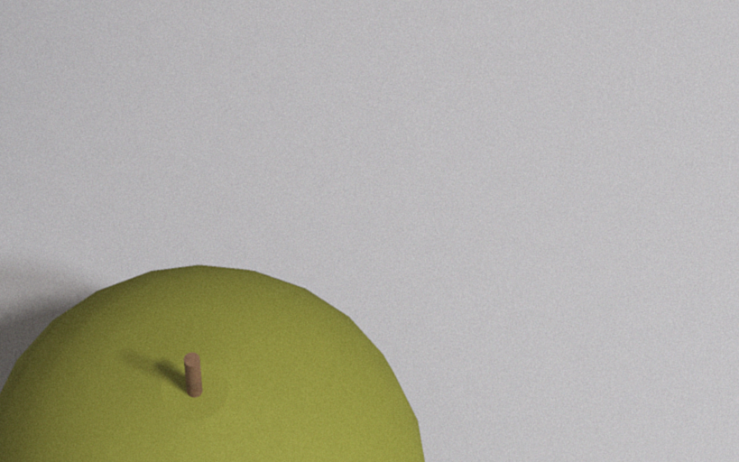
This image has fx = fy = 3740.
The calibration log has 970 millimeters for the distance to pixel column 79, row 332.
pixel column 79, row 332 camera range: 970 millimeters.
